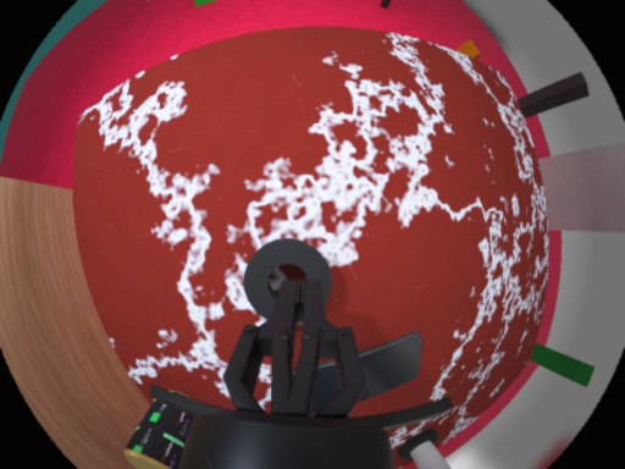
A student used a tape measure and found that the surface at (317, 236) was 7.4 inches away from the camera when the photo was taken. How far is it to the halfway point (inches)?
3.7 inches
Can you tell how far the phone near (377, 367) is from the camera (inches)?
7.7 inches
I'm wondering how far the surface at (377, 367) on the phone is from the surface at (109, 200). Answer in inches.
14.2 inches
